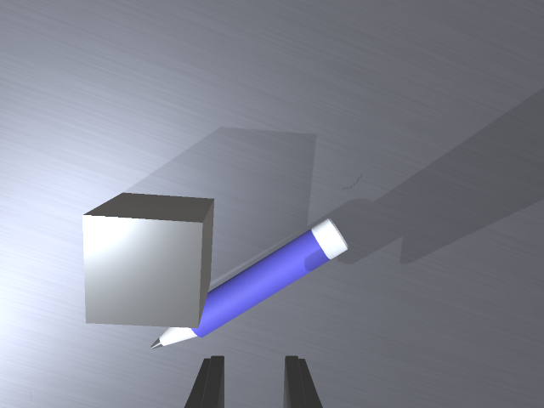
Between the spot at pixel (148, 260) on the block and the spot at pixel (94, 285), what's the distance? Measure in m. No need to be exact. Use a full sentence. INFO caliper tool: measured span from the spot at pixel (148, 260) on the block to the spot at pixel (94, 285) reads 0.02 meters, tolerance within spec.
Measured point to point, the spot at pixel (148, 260) on the block and the spot at pixel (94, 285) are 0.02 meters apart.
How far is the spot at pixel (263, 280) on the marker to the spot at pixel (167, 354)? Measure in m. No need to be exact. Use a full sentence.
The vector from the spot at pixel (263, 280) on the marker to the spot at pixel (167, 354) has a length of 0.06 meters.
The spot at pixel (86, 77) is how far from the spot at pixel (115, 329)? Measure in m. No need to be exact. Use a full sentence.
Between the spot at pixel (115, 329) and the spot at pixel (86, 77), the distance is 0.11 meters.
